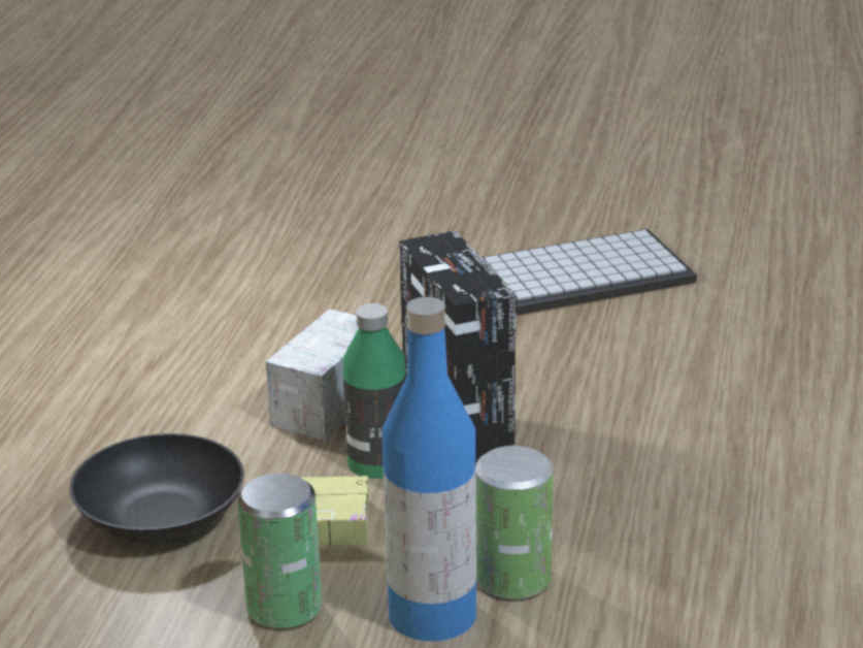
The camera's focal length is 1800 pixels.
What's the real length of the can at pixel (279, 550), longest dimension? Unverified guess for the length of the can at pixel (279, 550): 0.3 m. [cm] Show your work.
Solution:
Depth ~ 153.9 cm
Endpoints: (275, 473), (284, 629)
Span in the image = sqrt((284 - 275)**2 + (629 - 473)**2) = 156 px
True span = depth * span in the image / focal length = 153.9 * 156 / 1800 = 13.3 cm
